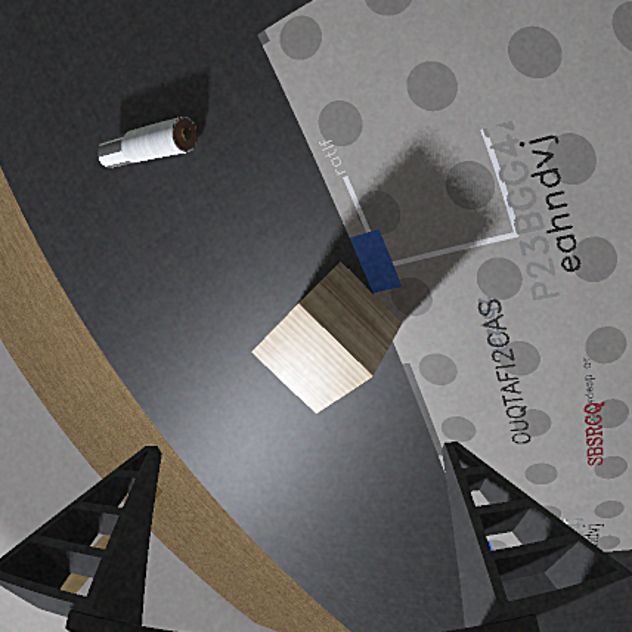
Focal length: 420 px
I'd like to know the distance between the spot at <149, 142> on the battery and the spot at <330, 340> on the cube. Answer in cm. 13.2 centimeters
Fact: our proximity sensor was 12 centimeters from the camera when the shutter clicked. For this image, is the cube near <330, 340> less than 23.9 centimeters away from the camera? yes
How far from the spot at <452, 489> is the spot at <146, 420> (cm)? 272.7 centimeters
